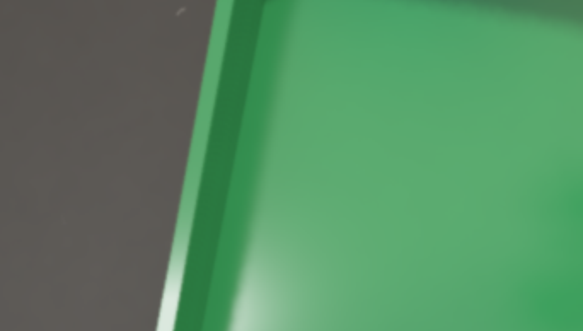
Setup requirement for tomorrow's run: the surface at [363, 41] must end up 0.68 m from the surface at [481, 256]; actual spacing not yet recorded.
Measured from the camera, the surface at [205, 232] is 0.22 m away.
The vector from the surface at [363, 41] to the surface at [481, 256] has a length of 0.08 m.
